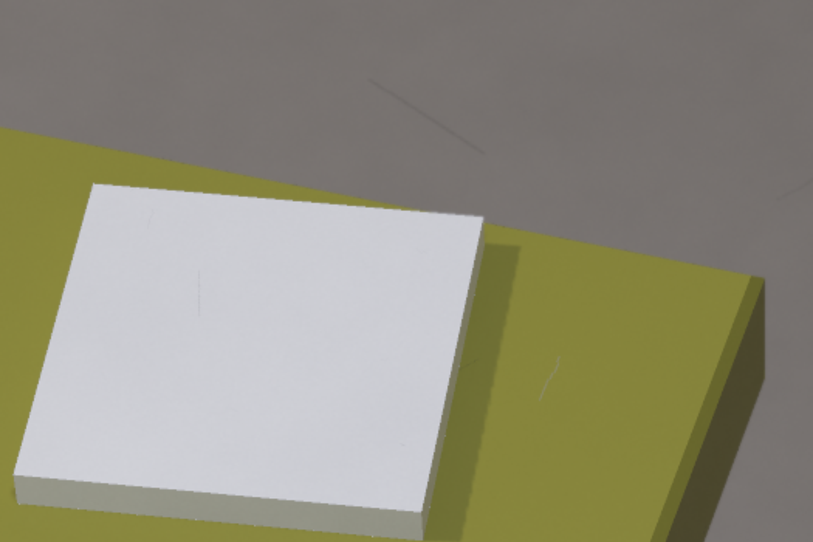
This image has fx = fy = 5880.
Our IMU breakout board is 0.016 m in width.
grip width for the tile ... 0.07 m.
